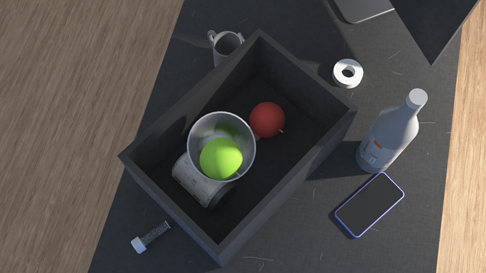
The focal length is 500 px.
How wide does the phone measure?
7 centimetres wide.

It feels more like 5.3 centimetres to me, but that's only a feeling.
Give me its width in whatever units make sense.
7 centimetres

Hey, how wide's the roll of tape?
6.6 centimetres

